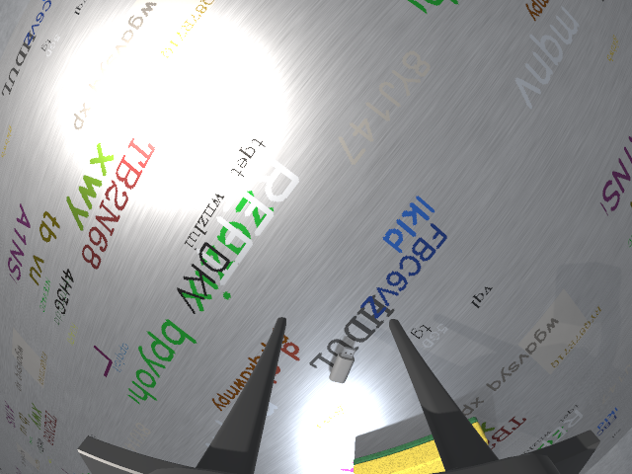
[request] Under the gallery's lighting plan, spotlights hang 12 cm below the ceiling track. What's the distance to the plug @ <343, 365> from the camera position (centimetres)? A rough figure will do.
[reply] 19
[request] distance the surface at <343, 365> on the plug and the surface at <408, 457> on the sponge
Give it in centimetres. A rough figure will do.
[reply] 11
